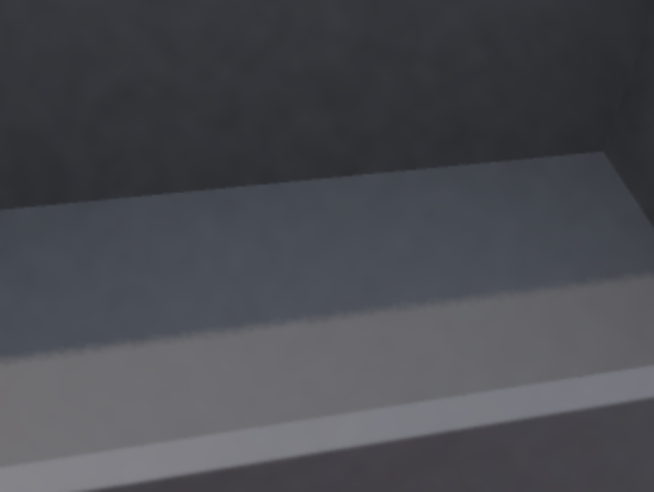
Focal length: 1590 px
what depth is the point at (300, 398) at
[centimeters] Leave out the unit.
24

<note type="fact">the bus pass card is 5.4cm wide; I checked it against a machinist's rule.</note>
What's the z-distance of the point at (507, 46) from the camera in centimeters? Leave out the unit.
27.1

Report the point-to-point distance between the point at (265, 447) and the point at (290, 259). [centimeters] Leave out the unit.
11.4

